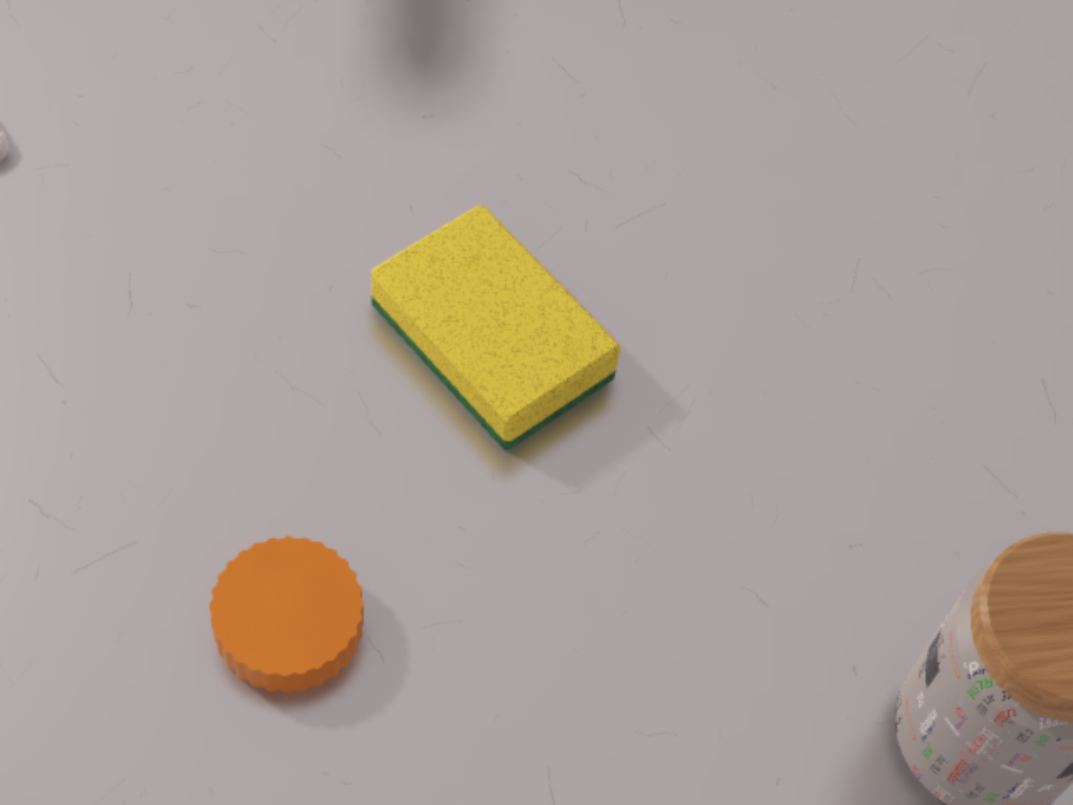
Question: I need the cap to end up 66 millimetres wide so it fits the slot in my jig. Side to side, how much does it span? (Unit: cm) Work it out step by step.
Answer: Depth ≈ 64.3 cm
Opposite edges: (212, 614), (362, 614)
Span in pixels = 362 - 212 = 150 px
Focal length ≈ 1730 px
Actual span = depth * span in pixels / focal length = 64.3 * 150 / 1730 = 5.6 cm
